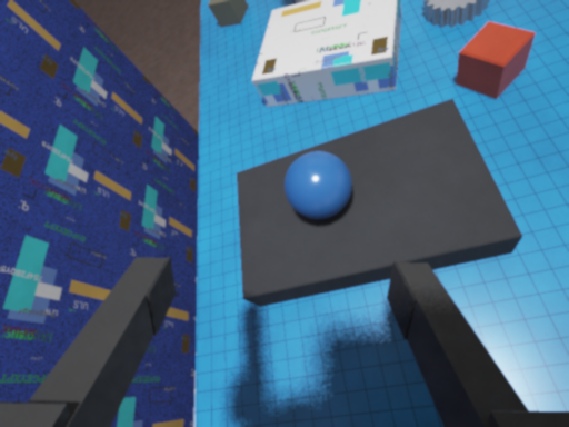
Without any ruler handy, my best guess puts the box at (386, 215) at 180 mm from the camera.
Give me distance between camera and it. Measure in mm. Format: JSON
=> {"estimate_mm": 195}
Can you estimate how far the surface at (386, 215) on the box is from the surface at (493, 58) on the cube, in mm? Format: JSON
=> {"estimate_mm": 123}
